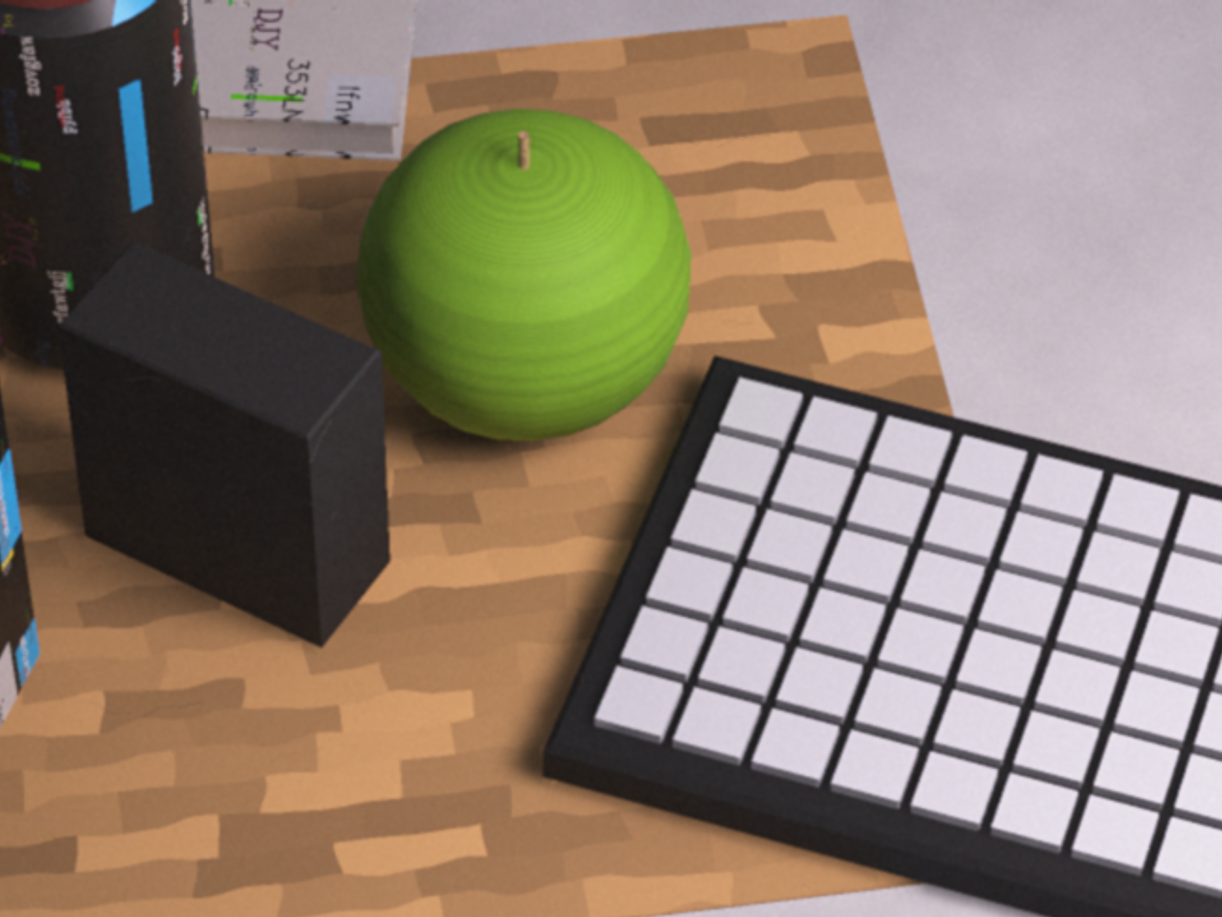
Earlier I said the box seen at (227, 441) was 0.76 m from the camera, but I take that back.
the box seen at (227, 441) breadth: 0.08 m.
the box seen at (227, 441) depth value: 1 m.
